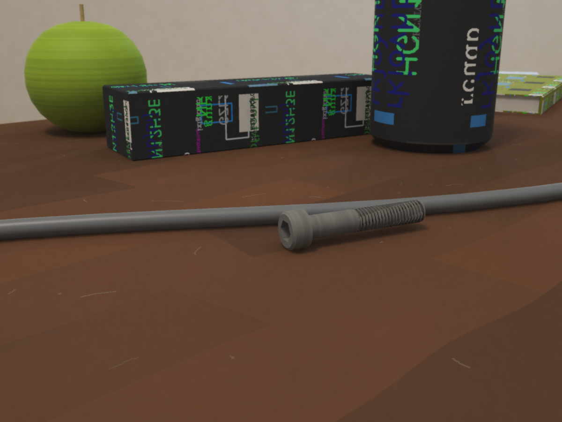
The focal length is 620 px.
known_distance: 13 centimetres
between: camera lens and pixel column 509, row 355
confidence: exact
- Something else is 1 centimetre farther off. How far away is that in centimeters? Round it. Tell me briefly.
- Going by the figure you gave, it's 14 centimetres.
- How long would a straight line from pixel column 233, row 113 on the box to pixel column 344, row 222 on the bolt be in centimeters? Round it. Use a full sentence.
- In the real scene, pixel column 233, row 113 on the box and pixel column 344, row 222 on the bolt are separated by 16 centimetres, point to point.
